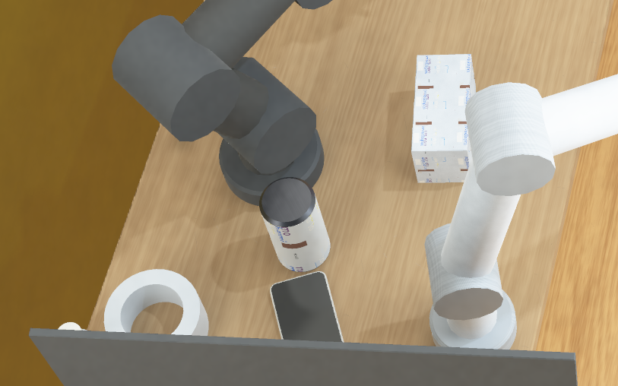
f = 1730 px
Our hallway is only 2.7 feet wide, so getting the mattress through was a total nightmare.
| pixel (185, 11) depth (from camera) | 10.4 feet |
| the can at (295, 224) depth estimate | 6.5 feet |
